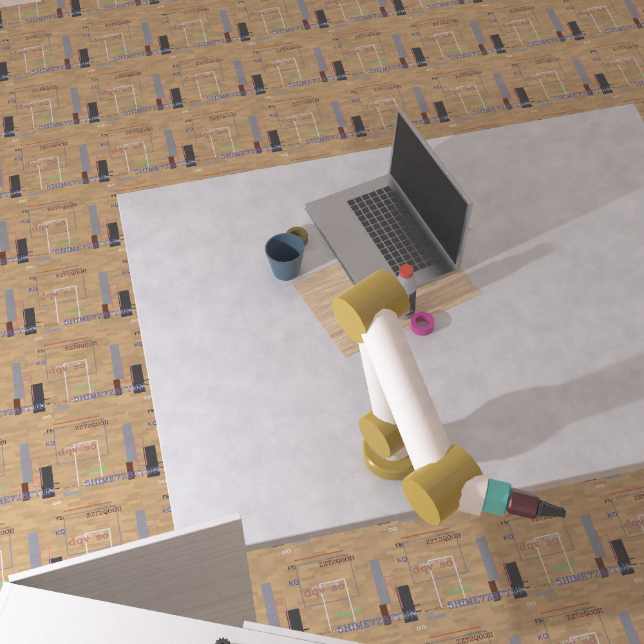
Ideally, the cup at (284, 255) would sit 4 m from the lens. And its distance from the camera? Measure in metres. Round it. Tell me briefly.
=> The camera is 3 m from the cup at (284, 255).
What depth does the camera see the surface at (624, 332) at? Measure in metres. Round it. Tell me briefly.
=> 2.9 m or so.
